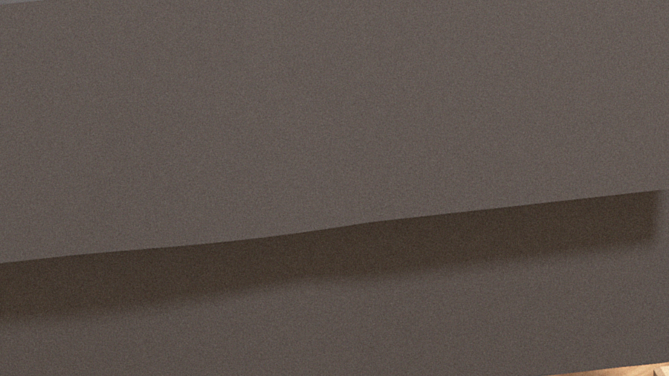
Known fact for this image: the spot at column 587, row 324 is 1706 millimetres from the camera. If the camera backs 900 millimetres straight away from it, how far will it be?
2606 millimetres
